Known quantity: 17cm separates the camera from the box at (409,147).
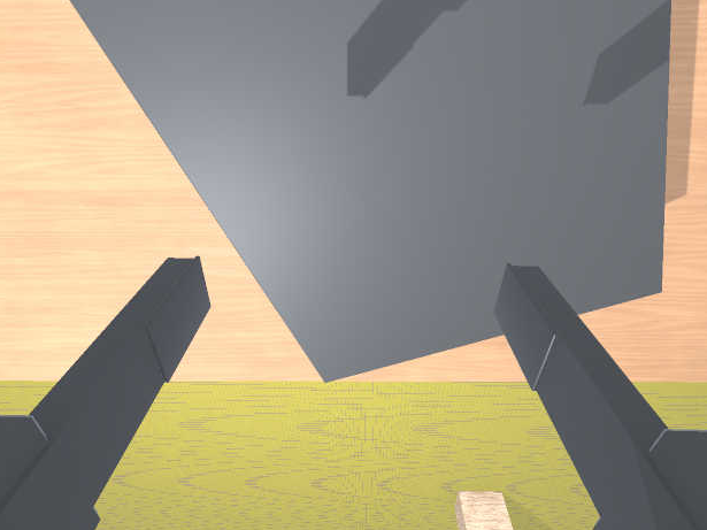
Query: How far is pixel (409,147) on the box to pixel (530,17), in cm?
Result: approximately 6.6cm
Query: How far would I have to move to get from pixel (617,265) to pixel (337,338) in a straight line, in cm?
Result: approximately 16.5cm
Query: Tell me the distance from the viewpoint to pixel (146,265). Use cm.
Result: approximately 29.2cm
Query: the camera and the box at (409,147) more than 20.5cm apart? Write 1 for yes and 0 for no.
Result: 0
